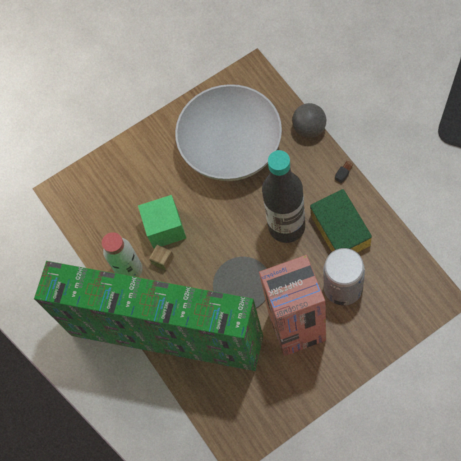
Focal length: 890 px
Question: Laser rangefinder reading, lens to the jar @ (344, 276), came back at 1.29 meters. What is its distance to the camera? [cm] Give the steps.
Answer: Depth = 129.0 cm (your figure)
So the depth is 129.0 cm.
